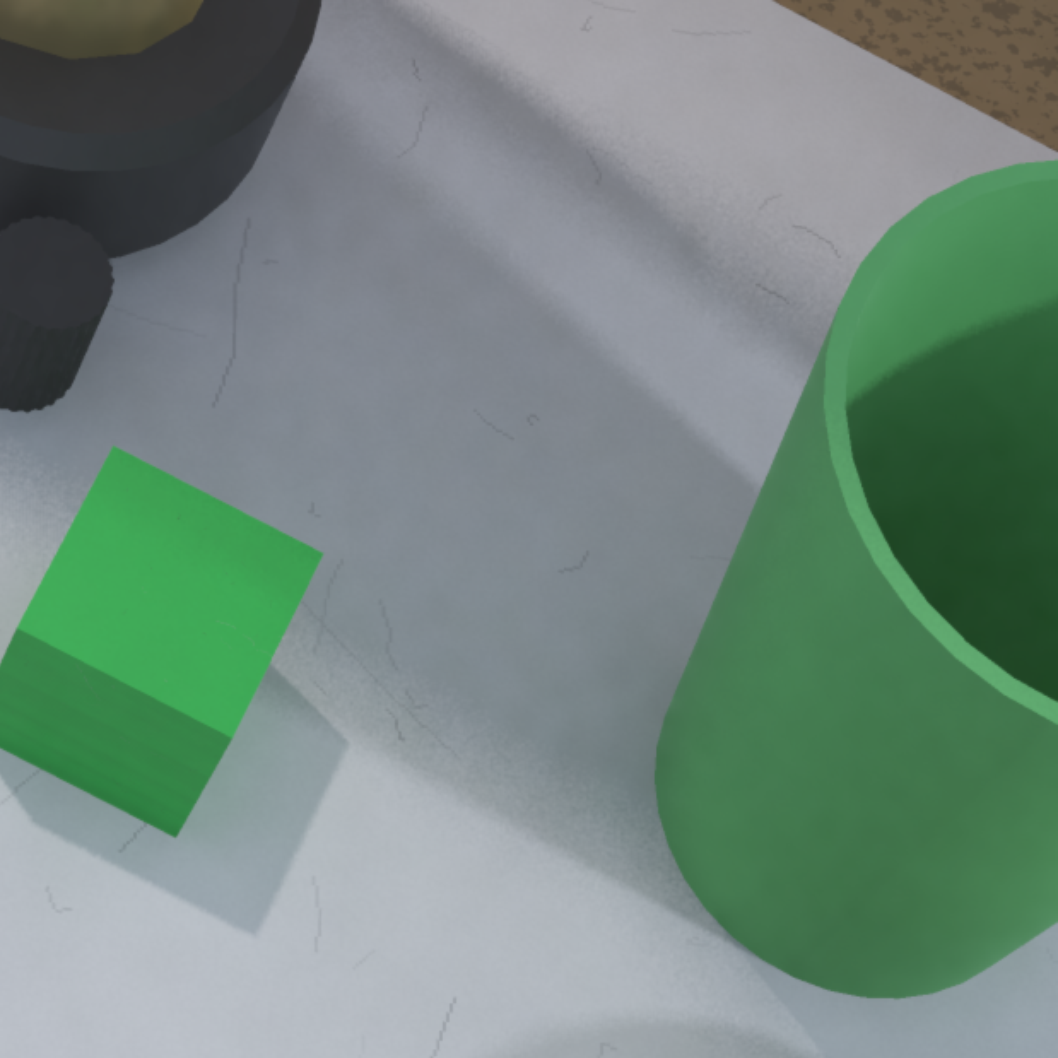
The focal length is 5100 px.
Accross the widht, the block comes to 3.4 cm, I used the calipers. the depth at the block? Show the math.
True span = 3.4 cm (as stated)
Edges: (37, 587), (252, 696)
Span in pixels = √((252 − 37)² + (696 − 587)²) = 241 px
Distance = focal length × true span ÷ span in pixels = 5100 × 3.4 ÷ 241 = 72.0 cm
